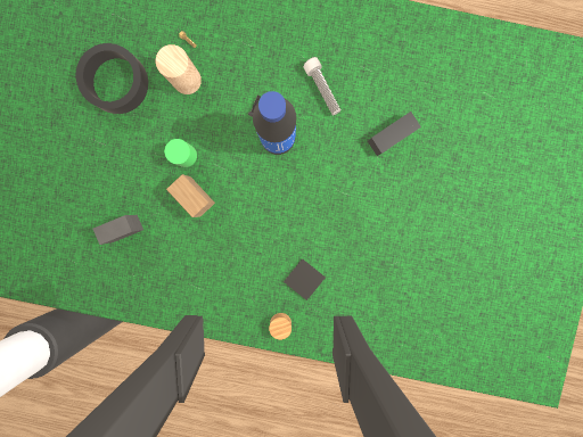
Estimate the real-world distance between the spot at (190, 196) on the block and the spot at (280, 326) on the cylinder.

approx 0.243 m

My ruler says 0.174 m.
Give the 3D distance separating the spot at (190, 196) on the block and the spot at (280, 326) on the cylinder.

It's 0.174 m, as stated.

